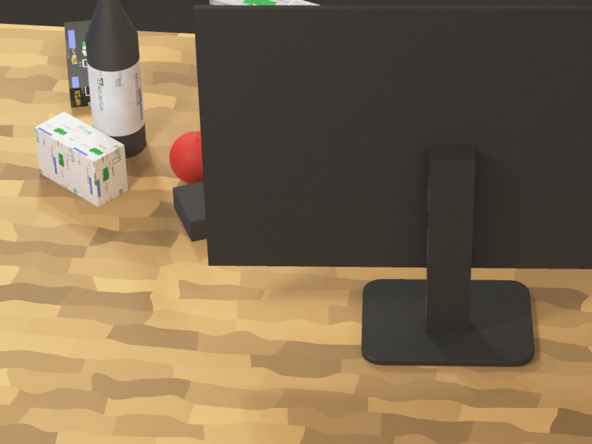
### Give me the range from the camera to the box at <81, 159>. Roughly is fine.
2.8m.

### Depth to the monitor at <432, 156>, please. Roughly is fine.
2.4m.

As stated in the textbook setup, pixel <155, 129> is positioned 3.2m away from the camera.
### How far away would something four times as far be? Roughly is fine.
12.8m.

